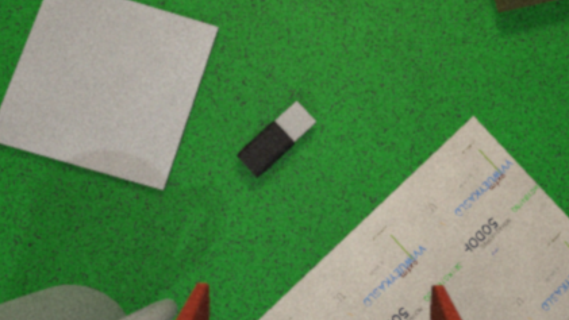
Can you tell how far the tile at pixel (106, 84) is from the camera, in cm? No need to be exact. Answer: 31cm
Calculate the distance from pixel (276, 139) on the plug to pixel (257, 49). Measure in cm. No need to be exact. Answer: 6cm
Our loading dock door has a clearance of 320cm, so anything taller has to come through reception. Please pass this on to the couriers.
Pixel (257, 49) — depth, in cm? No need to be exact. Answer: 32cm
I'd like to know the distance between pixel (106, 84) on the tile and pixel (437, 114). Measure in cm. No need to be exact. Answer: 19cm
